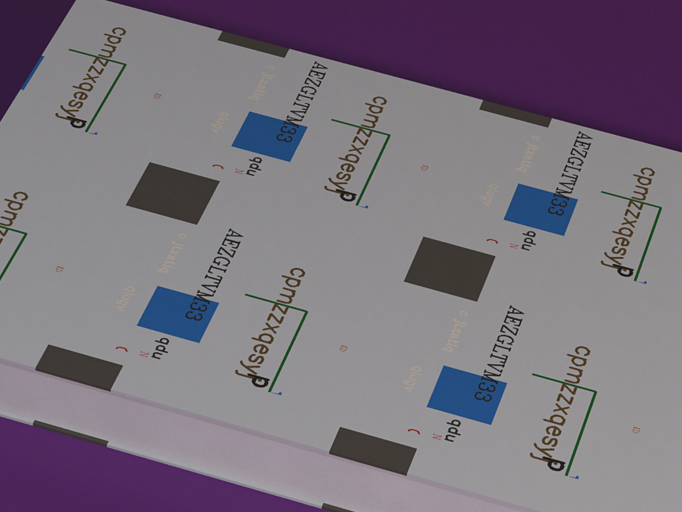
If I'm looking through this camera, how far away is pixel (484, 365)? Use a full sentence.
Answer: The depth of pixel (484, 365) is 927 mm.
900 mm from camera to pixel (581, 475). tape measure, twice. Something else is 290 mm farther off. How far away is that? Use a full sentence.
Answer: Going by the figure you gave, it's 1190 mm.
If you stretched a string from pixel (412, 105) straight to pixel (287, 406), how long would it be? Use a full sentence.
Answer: The direct distance between pixel (412, 105) and pixel (287, 406) works out to 145 mm.
